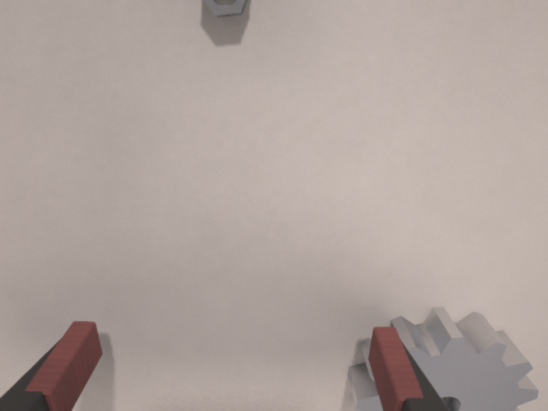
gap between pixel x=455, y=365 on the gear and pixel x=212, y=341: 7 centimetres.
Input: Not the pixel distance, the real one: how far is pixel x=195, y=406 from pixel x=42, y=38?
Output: 11.6 centimetres
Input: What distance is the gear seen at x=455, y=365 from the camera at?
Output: 10.2 centimetres
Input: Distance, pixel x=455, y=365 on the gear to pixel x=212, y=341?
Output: 7 centimetres
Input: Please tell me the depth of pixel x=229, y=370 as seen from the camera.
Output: 11.9 centimetres
